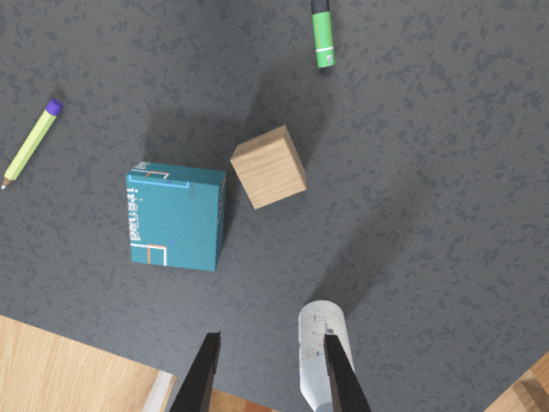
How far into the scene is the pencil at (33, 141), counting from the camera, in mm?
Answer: I'd estimate 340 mm.
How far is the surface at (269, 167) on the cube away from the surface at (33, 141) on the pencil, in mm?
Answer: 230 mm or so.
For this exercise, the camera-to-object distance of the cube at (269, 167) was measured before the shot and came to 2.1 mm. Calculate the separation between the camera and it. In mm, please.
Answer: It looks closer to 300 mm, so I'd double-check that 2.1 mm.
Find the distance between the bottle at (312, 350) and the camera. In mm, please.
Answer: Depth: 354 mm.
